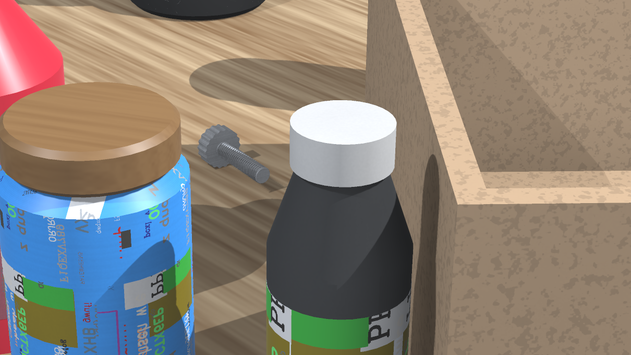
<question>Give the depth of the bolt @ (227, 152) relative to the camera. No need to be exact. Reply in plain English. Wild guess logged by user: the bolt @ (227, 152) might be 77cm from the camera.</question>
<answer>Seen from the camera, the bolt @ (227, 152) lies at a depth of 64cm.</answer>
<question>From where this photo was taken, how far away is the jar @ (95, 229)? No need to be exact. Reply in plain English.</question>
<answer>Along the camera's viewing axis, the jar @ (95, 229) is 41cm out.</answer>
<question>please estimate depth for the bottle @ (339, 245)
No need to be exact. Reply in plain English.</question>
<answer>Measured from the camera, the bottle @ (339, 245) is 39cm away.</answer>
